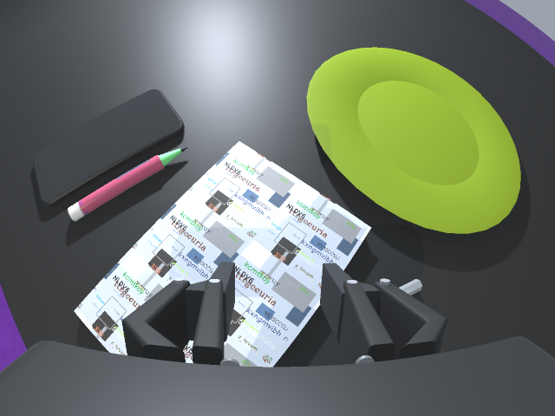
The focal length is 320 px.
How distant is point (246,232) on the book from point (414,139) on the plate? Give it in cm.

Around 18.7 cm.

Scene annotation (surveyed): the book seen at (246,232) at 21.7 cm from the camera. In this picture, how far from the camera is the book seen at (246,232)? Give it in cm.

21.7 cm.

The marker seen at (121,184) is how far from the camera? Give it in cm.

Around 22.8 cm.

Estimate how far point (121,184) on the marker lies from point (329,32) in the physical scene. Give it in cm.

Around 31.7 cm.

